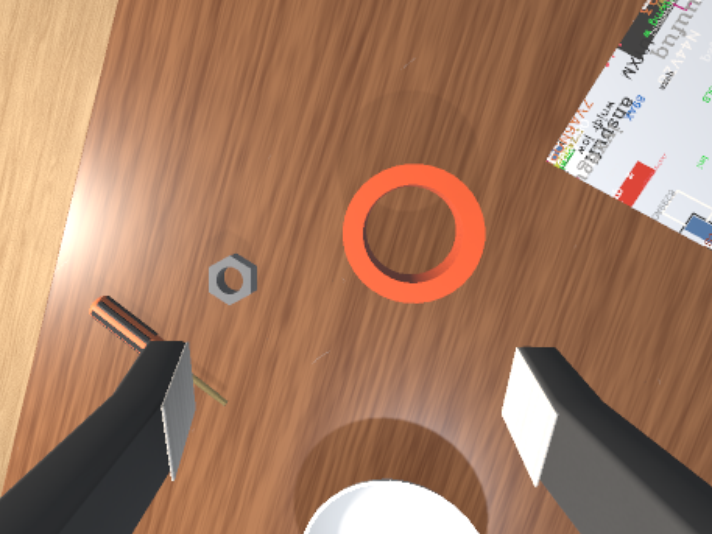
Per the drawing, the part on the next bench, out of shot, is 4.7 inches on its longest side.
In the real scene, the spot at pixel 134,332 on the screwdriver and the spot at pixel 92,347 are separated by 2.6 inches, point to point.
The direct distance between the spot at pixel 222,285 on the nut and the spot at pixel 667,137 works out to 15.2 inches.
